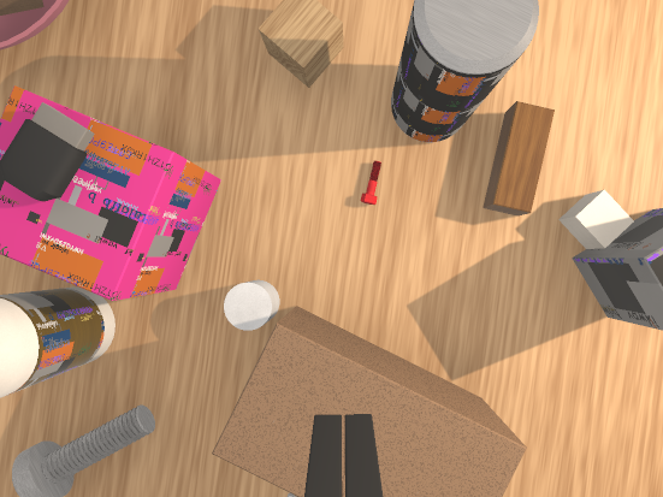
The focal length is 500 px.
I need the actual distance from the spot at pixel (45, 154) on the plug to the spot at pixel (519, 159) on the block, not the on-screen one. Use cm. Roughly 26 cm in a straight line.
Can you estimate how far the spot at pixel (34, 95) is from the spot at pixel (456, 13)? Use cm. I get 21 cm.
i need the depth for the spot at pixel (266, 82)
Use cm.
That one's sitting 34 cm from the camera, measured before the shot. The answer is 34 cm.
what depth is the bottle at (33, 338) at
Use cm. The depth is 26 cm.
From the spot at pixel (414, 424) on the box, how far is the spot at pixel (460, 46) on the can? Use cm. Straight line: 17 cm.
